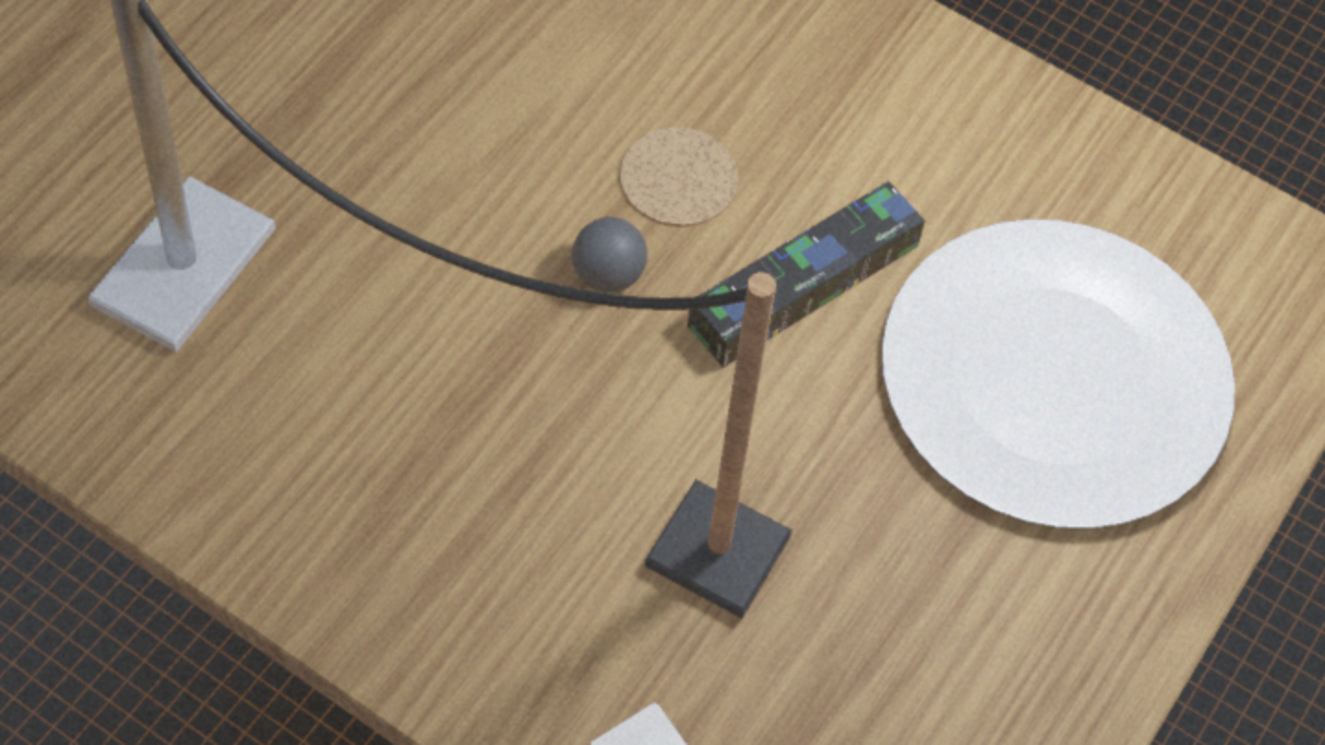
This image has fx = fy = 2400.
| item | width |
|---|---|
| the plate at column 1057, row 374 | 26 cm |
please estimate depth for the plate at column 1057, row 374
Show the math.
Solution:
True size: about 26.0 cm (from the question)
Edges: (900, 294), (1217, 453)
Apparent size = sqrt((1217 - 900)^2 + (453 - 294)^2) = 355 px
Distance = focal length * true size / apparent size = 2400 * 26.0 / 355 = 175.8 cm
